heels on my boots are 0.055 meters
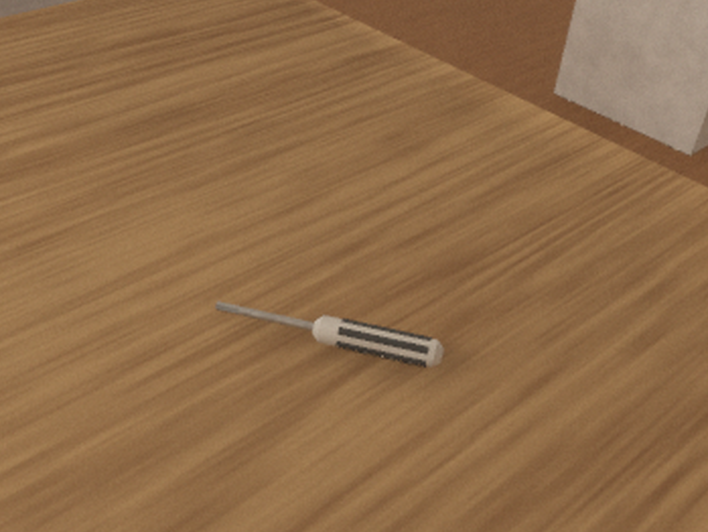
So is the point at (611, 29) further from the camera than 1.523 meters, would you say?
yes
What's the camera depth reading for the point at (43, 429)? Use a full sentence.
The point at (43, 429) is at a depth of 0.262 meters.
